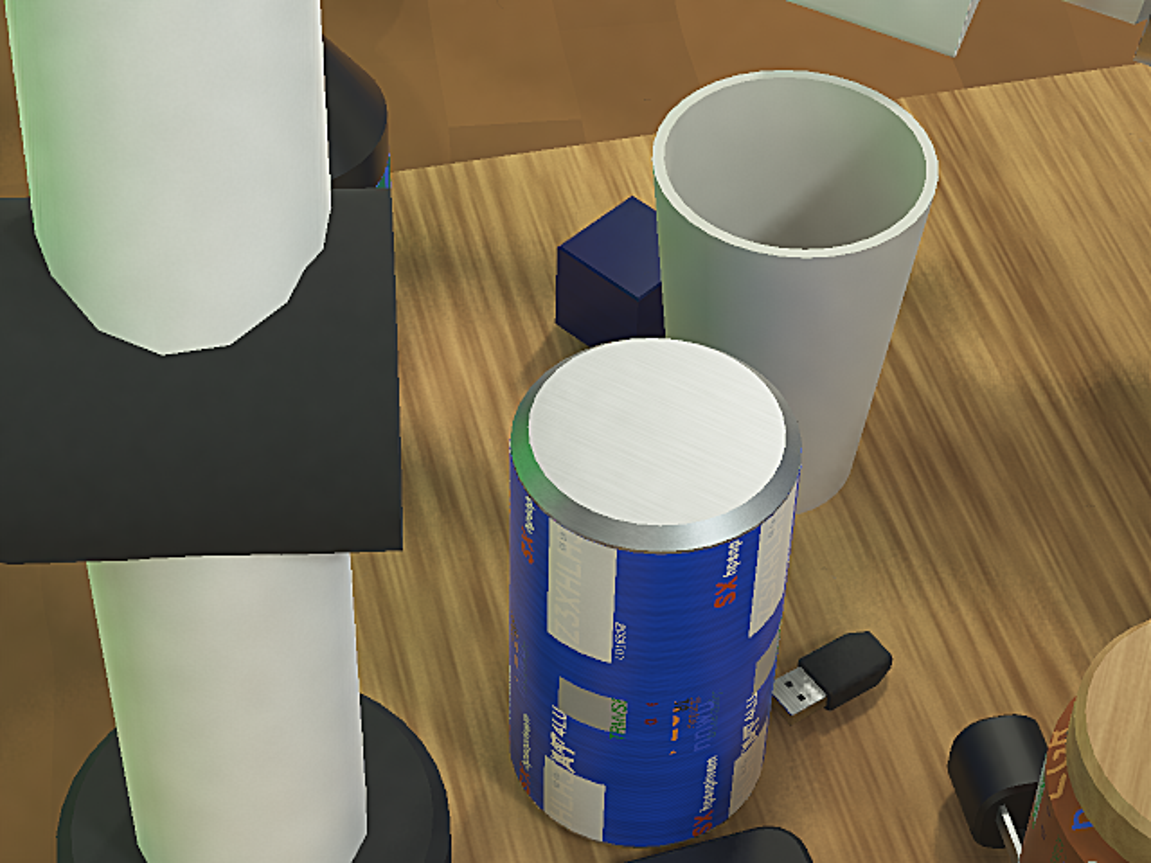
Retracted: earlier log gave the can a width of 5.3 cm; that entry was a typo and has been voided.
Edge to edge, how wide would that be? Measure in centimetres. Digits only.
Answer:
6.4
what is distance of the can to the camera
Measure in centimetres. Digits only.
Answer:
56.5
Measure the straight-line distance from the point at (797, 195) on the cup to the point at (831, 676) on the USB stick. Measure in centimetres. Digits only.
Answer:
13.4
